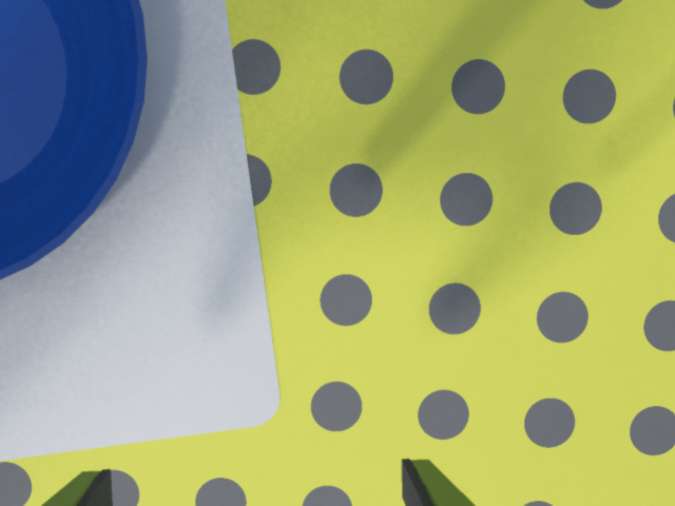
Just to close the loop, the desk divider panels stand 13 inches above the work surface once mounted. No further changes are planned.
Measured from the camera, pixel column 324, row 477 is 8.5 inches away.
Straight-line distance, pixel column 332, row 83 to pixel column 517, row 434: 6.2 inches.
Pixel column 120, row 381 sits 8 inches from the camera.
